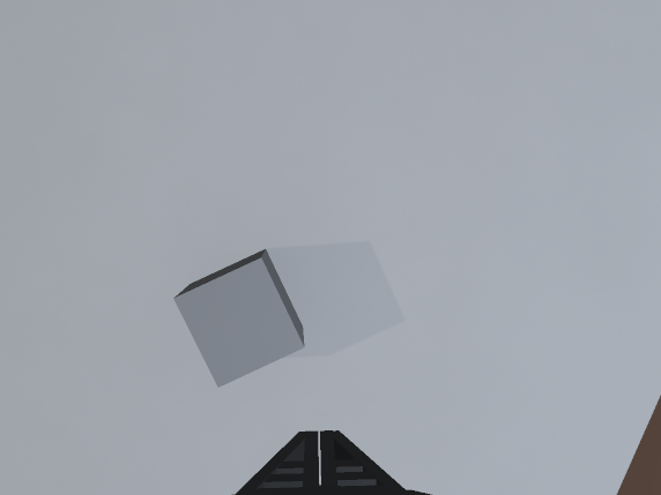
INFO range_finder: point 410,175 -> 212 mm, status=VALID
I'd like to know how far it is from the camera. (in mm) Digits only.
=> 212
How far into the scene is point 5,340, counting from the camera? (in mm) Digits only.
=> 208
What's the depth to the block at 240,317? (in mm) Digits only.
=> 183
